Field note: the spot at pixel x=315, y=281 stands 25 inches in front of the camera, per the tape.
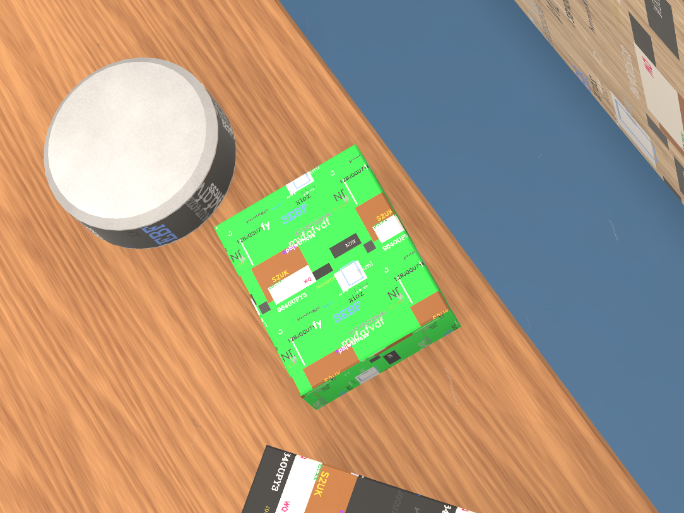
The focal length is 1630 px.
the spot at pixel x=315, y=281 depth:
25 inches
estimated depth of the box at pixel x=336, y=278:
24.9 inches
